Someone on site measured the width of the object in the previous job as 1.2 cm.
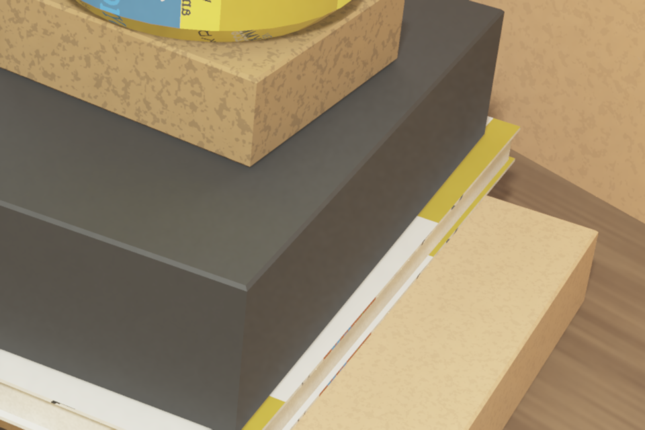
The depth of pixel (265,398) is 40.8 cm.
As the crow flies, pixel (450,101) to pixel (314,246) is 8.8 cm.
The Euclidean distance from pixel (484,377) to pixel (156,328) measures 9.6 cm.
